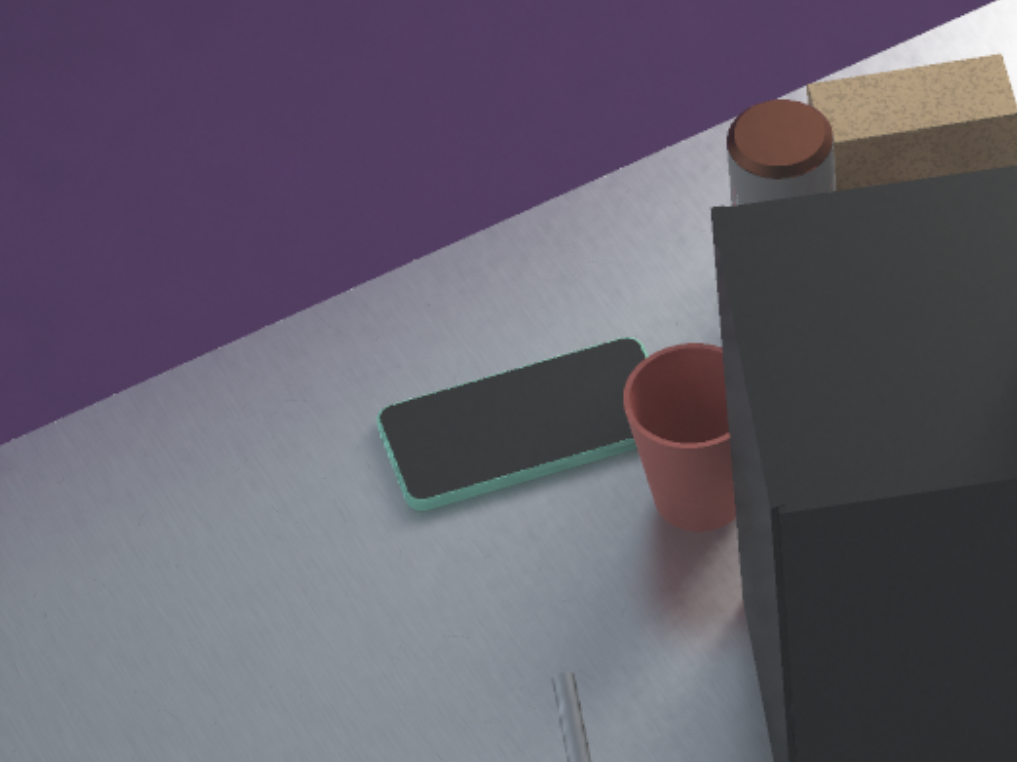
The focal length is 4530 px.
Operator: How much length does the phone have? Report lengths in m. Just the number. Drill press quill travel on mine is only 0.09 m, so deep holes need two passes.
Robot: 0.12
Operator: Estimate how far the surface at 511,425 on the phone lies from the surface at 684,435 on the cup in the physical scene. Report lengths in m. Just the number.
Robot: 0.09
